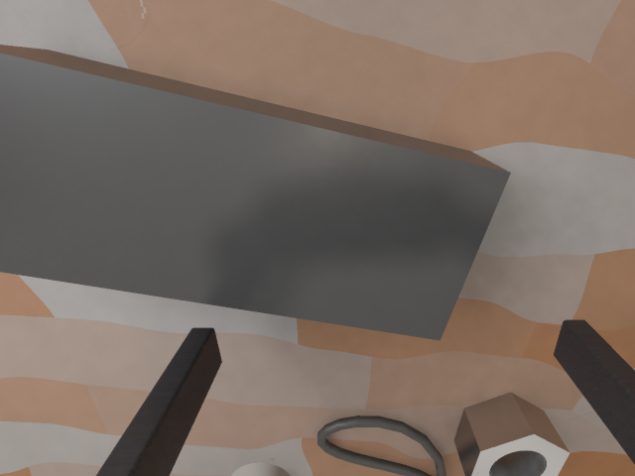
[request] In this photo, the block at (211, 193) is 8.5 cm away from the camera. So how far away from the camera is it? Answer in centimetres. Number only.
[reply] 8.5
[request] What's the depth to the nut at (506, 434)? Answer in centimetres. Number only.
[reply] 13.2
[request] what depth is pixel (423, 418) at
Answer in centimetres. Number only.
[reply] 15.5
